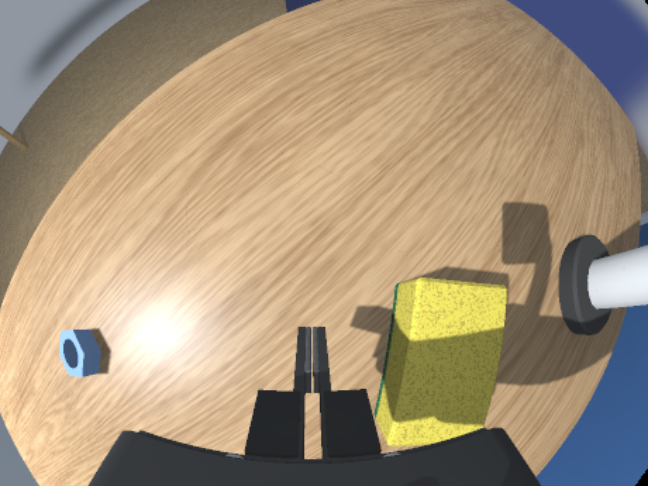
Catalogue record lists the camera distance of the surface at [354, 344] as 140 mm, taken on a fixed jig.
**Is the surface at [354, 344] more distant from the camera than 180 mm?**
No

